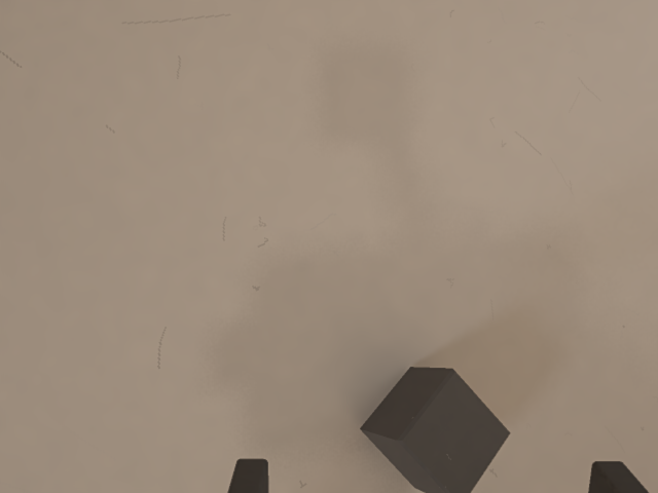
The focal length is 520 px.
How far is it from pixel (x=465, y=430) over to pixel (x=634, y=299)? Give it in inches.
5.8 in

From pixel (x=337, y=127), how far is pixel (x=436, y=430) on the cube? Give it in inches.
5.2 in

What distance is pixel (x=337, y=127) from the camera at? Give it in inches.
9 in

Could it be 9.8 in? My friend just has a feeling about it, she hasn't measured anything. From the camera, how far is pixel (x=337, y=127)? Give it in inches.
9 in

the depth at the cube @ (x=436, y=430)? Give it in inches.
7.1 in

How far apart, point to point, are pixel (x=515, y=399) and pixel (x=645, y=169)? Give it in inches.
6.3 in

